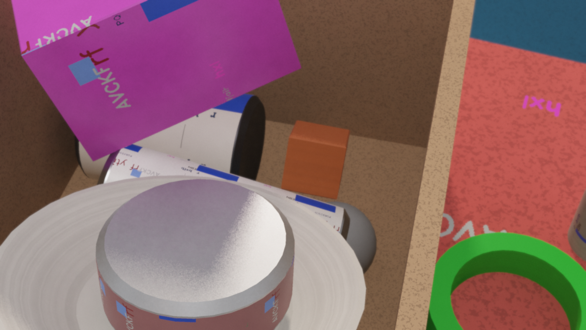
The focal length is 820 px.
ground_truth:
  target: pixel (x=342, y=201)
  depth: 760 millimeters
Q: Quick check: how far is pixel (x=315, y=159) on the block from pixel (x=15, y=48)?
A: 249 millimeters
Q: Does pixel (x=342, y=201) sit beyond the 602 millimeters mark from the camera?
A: yes
